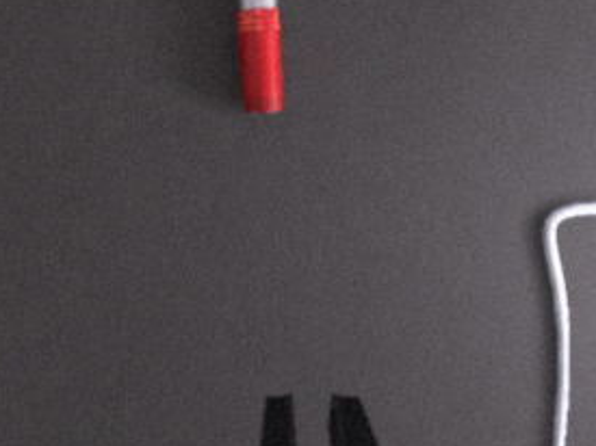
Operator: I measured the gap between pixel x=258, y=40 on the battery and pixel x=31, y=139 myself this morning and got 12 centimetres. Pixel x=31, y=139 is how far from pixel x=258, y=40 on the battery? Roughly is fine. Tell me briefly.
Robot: Taking depth into account, pixel x=258, y=40 on the battery and pixel x=31, y=139 are 12 centimetres apart.
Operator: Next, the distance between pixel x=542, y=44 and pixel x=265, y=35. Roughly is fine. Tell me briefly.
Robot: In the real scene, pixel x=542, y=44 and pixel x=265, y=35 are separated by 16 centimetres, point to point.
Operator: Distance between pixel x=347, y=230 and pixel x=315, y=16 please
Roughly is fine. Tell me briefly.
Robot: Going straight from pixel x=347, y=230 to pixel x=315, y=16 covers 11 centimetres.
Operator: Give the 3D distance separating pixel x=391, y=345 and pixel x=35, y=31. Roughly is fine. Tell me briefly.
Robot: In the real scene, pixel x=391, y=345 and pixel x=35, y=31 are separated by 26 centimetres, point to point.
